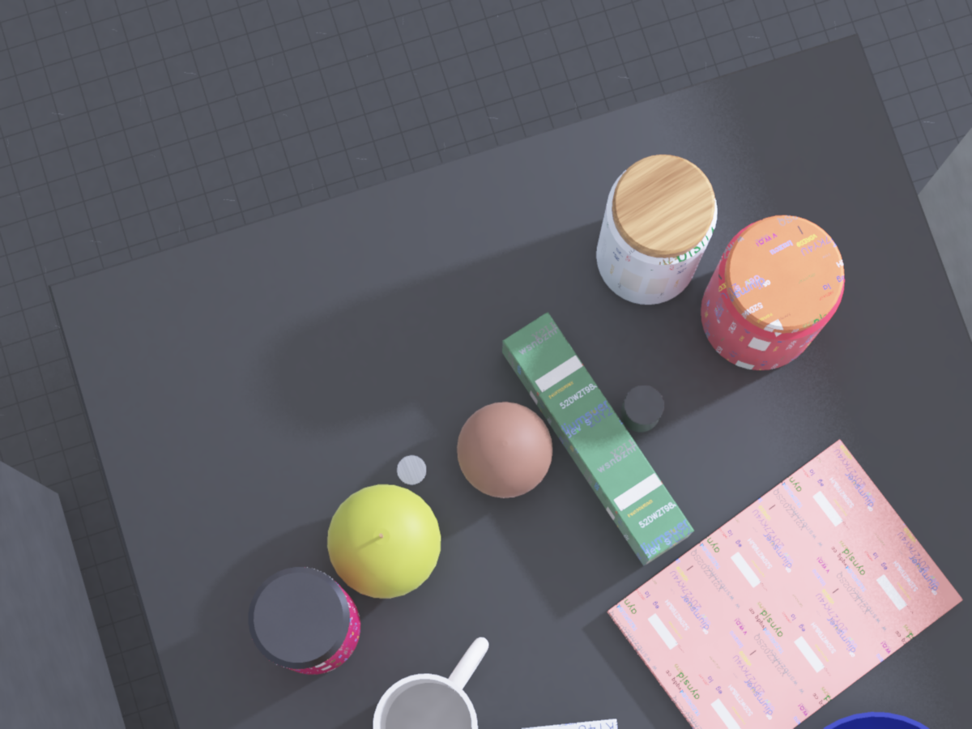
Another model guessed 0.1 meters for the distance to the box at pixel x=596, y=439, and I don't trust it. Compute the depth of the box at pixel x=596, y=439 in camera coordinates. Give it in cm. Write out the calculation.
Physical size ≈ 18.3 cm
Opposite edges: (523, 328), (669, 548)
Size in the image = √((669 − 523)² + (548 − 328)²) = 264 px
Focal length ≈ 2090 px
Distance from the camera = focal length × physical size / size in the image = 2090 × 18.3 / 264 = 144.9 cm
